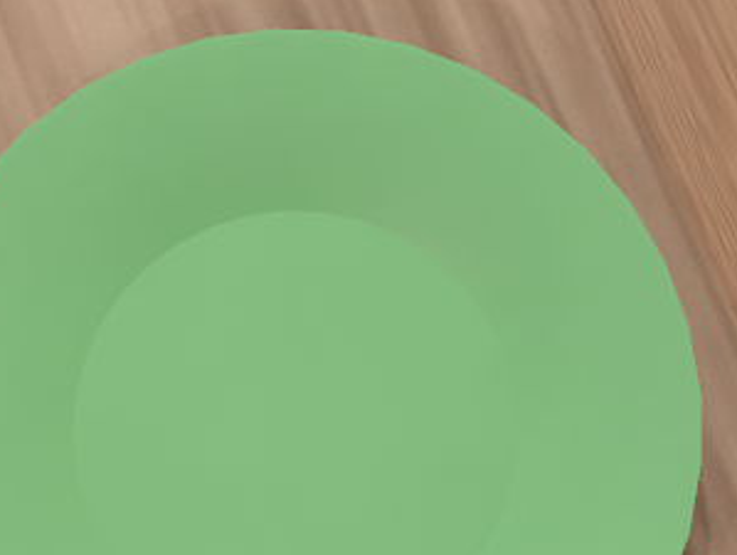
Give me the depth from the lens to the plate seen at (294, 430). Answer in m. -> about 0.482 meters
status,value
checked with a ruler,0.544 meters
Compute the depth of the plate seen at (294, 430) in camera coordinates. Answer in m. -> 0.544 meters
